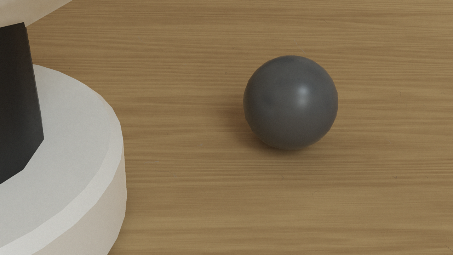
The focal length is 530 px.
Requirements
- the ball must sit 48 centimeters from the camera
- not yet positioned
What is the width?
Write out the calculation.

Depth ~ 23.0 cm
Opposite edges: (256, 135), (324, 68)
Size in pixels = sqrt((324 - 256)**2 + (135 - 68)**2) = 95 px
Actual size = depth * size in pixels / focal length = 23.0 * 95 / 530 = 4.1 cm
